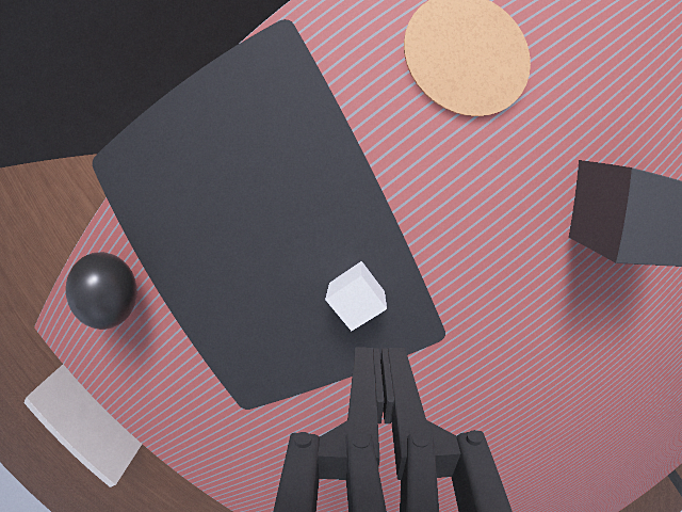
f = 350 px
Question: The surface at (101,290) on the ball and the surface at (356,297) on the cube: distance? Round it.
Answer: 0.2 metres

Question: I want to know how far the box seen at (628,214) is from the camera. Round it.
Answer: 0.18 metres

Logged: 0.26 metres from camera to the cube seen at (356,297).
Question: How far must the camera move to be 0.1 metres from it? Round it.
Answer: 0.16 metres

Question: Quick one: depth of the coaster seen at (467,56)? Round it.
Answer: 0.23 metres

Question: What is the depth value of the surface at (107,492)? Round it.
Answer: 1.66 metres

